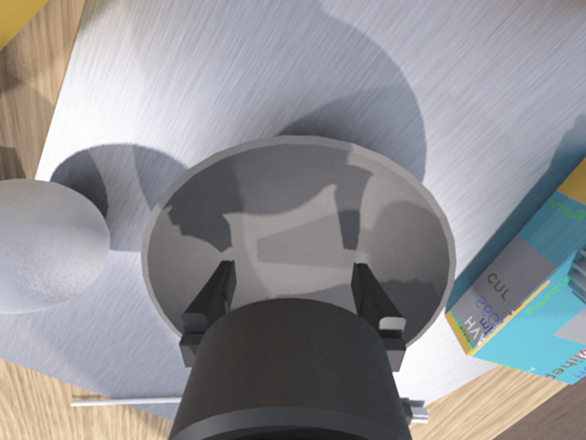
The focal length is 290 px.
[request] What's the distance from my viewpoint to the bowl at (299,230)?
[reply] The bowl at (299,230) sits about 173 mm away.
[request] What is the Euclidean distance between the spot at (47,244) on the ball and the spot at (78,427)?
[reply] About 306 mm apart.
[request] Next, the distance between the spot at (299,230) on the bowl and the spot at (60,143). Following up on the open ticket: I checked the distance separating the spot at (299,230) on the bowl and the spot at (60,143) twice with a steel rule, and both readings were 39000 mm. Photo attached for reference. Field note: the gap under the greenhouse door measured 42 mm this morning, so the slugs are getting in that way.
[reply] 39000 mm can't be right. It looks like about 139 mm.
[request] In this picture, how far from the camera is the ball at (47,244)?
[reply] Looks like 126 mm.
